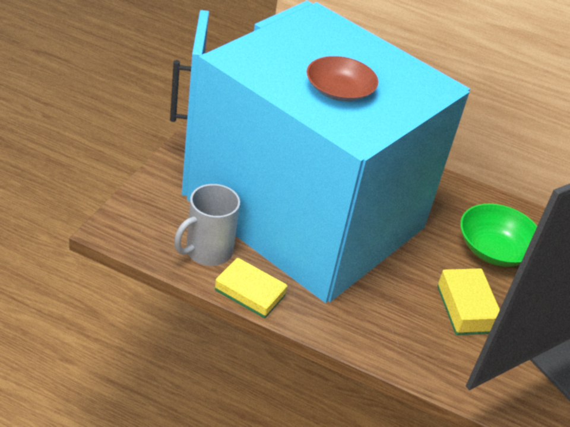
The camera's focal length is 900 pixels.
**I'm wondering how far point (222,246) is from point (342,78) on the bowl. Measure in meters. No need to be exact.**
0.3 m.

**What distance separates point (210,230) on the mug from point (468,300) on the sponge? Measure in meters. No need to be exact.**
0.4 m.

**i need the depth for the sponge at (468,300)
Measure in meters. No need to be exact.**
1.4 m.

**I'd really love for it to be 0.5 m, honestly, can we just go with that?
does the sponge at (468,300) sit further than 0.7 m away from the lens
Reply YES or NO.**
YES.

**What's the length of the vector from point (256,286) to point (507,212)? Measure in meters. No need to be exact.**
0.5 m.

